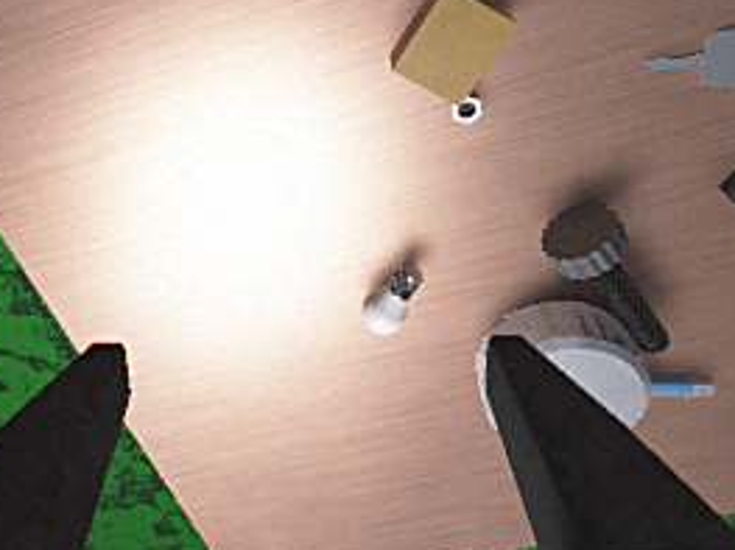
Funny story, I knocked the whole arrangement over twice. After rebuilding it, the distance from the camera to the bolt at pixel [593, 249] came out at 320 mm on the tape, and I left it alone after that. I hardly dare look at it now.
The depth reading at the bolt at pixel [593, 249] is 320 mm.
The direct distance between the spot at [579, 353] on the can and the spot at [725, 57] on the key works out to 154 mm.
